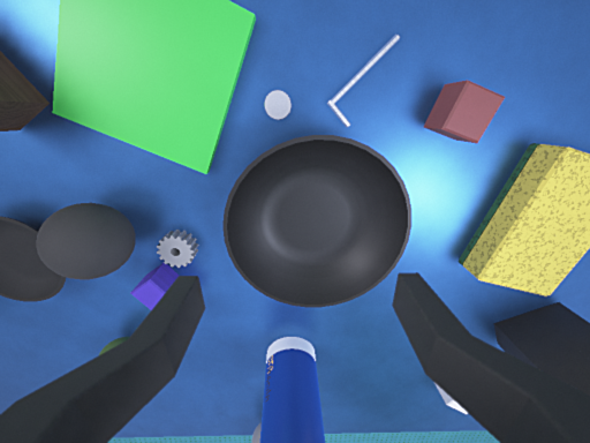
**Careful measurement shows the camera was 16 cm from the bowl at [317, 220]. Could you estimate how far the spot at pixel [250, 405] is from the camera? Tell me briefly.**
Depth: 24 cm.

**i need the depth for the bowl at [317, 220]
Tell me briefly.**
Based on your figure, 16 cm.

